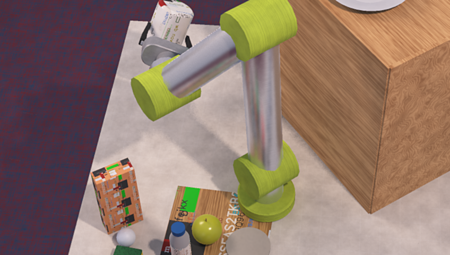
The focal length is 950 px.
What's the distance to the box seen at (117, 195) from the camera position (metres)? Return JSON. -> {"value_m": 2.08}
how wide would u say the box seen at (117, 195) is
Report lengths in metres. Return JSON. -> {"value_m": 0.1}
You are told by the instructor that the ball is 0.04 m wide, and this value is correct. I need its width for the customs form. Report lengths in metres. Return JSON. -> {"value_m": 0.04}
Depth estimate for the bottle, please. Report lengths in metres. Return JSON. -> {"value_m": 1.96}
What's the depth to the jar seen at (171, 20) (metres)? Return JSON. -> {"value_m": 2.13}
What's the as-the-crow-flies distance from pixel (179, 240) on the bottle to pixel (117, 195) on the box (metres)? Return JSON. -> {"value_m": 0.17}
